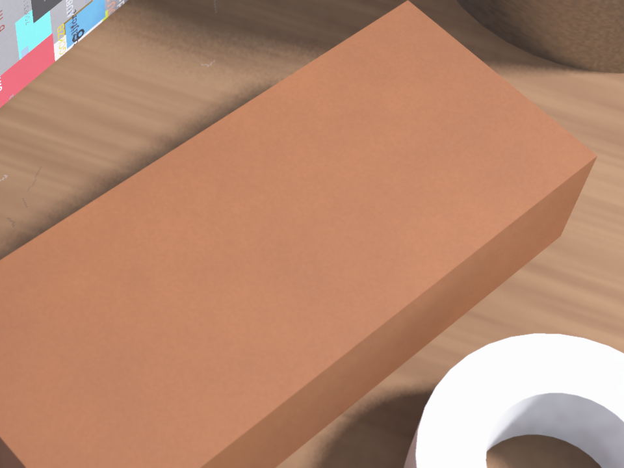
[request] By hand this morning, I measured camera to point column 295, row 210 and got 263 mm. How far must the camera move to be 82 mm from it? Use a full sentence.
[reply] Going by the figure you gave, it's 181 mm.
